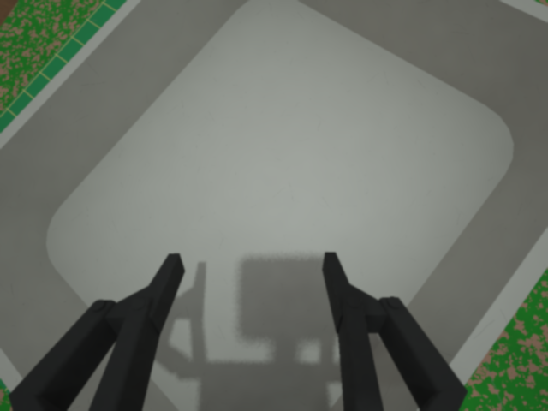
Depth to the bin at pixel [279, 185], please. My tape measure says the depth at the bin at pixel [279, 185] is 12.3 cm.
12.3 cm
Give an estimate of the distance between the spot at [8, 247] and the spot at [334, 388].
16.5 cm
